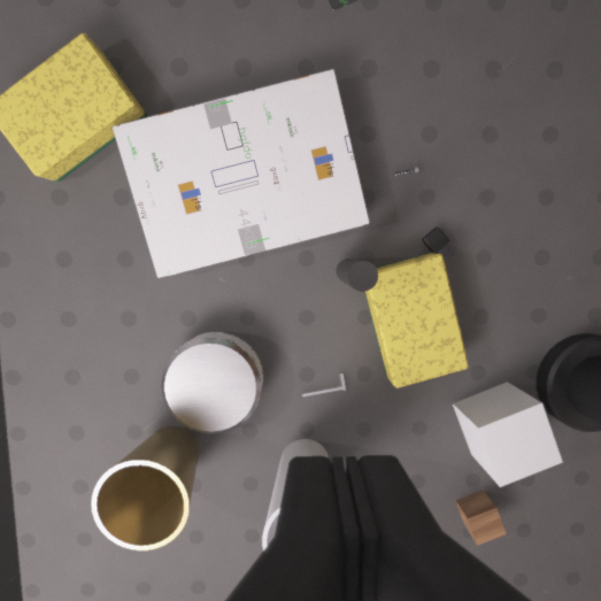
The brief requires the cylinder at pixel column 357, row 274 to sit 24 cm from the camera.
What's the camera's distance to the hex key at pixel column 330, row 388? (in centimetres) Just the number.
39.1
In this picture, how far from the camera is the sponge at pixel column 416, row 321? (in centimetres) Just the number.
35.5
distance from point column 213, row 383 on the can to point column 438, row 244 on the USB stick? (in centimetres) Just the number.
23.1
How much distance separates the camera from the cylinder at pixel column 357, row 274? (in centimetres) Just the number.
30.1
